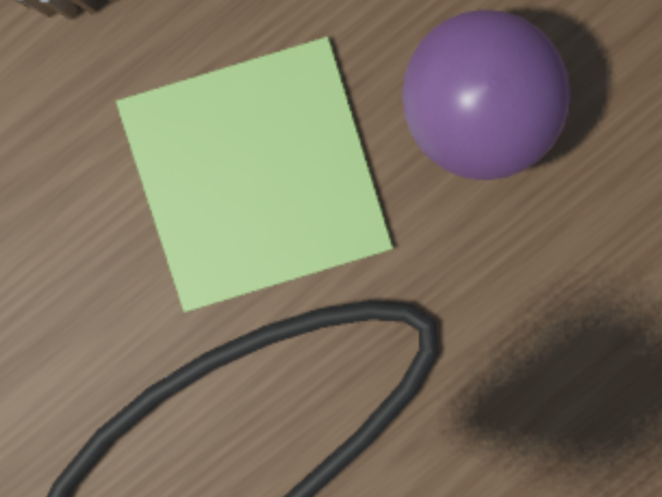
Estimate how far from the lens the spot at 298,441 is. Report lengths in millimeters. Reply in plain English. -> Depth: 280 millimetres.
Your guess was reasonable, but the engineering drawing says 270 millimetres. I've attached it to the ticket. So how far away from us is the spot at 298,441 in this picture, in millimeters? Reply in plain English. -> 270 millimetres from the camera.
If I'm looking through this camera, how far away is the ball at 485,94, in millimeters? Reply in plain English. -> The camera is 223 millimetres from the ball at 485,94.
